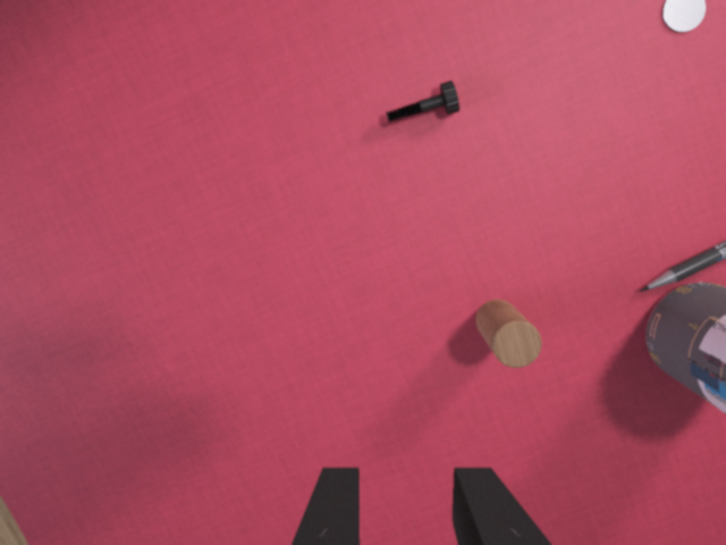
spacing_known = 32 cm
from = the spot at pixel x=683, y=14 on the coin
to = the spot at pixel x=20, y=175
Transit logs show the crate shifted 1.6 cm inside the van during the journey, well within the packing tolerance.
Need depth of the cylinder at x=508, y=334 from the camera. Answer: 23.5 cm
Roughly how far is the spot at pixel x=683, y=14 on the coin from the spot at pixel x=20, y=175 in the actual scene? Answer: 32 cm
